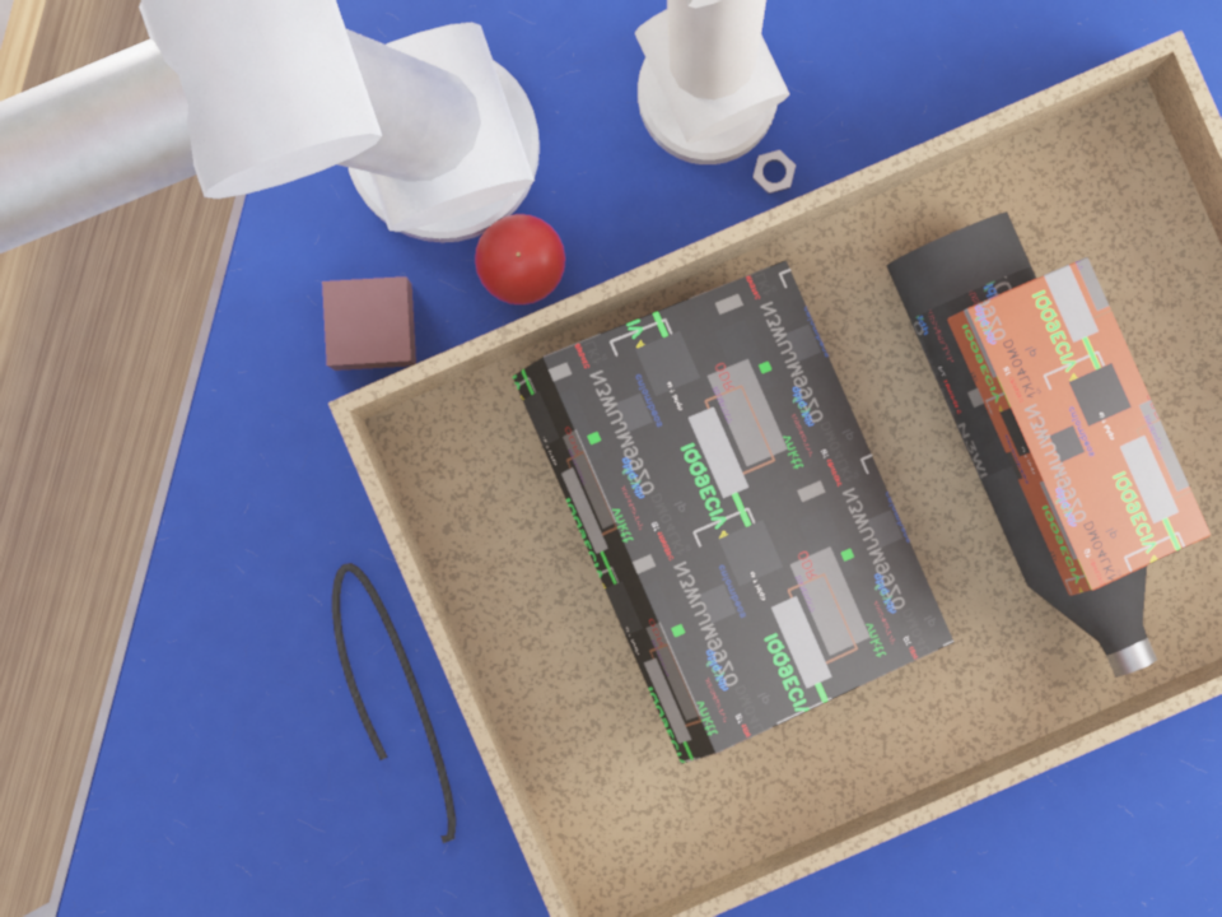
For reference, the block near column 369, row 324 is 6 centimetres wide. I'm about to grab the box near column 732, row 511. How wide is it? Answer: roughly 21 centimetres
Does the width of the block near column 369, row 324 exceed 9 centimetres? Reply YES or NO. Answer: NO
